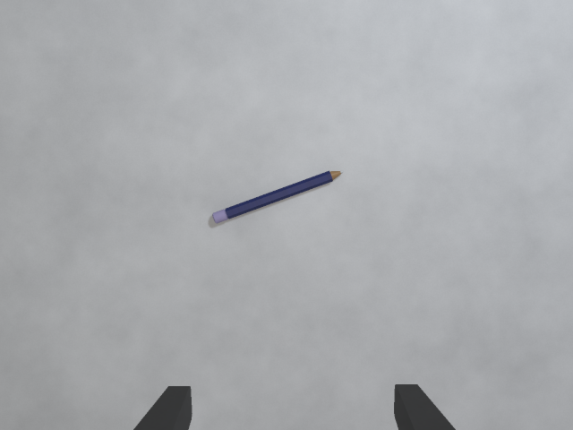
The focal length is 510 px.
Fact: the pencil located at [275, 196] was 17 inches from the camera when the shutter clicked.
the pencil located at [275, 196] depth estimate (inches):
17
